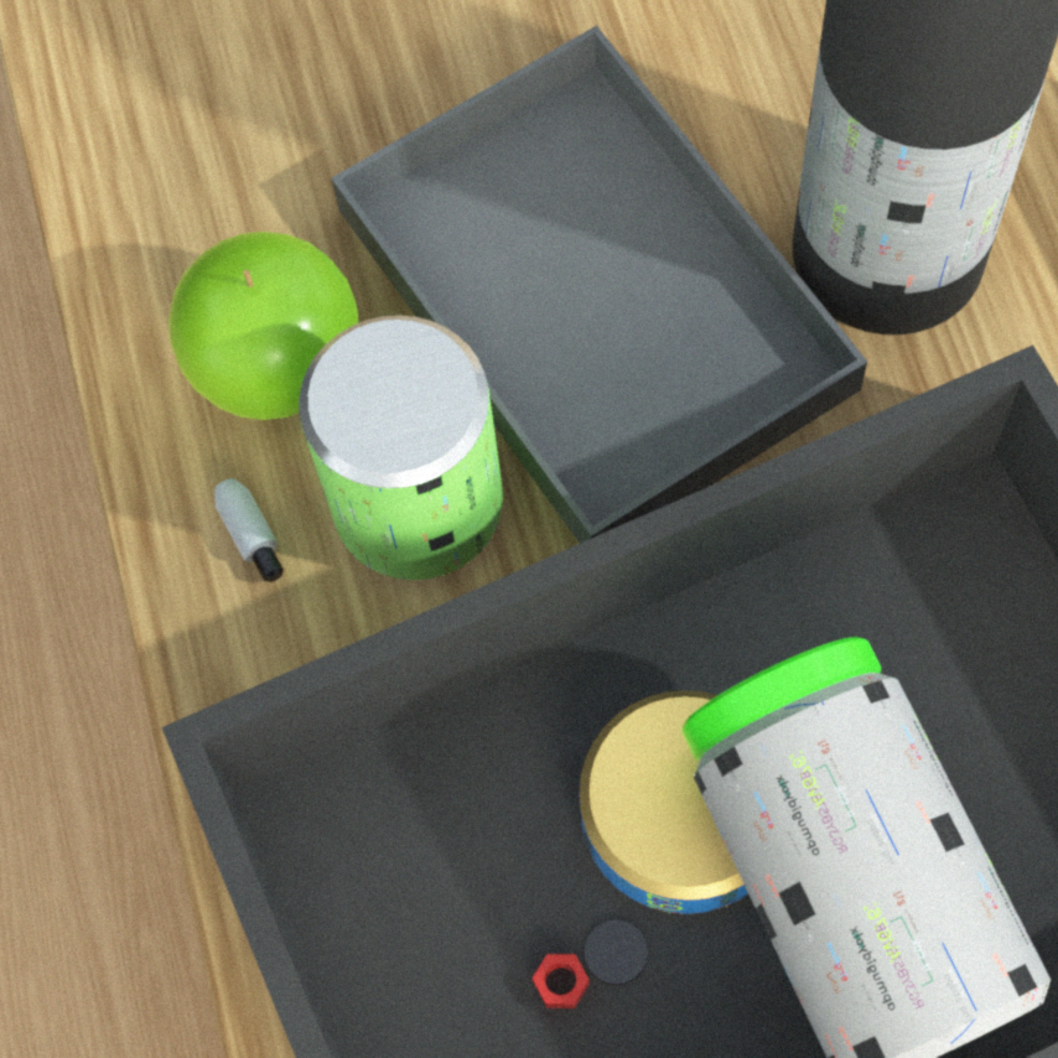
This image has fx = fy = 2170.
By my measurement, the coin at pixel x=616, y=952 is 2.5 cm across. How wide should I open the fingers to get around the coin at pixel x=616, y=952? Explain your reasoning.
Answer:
Physical size ≈ 2.5 cm, as given
So the width is 2.5 cm.
